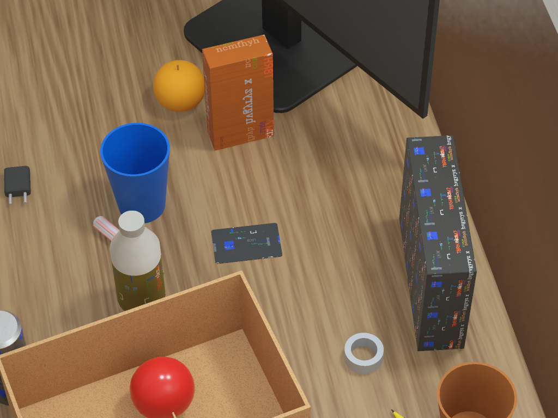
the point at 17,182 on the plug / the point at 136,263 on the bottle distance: 0.29 m
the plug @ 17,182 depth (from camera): 2.04 m
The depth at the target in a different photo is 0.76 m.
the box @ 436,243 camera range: 1.79 m
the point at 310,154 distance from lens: 2.09 m
